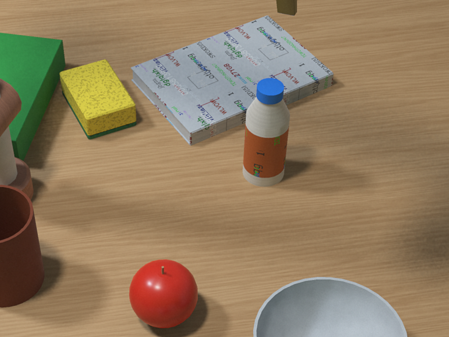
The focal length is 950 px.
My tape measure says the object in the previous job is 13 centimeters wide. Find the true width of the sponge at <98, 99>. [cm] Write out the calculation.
Distance from the camera ≈ 119.7 cm
Opposite edges: (73, 113), (122, 84)
Size in pixels = √((122 − 73)² + (113 − 84)²) = 57 px
True size = distance from the camera × size in pixels / focal length = 119.7 × 57 / 950 = 7.2 cm
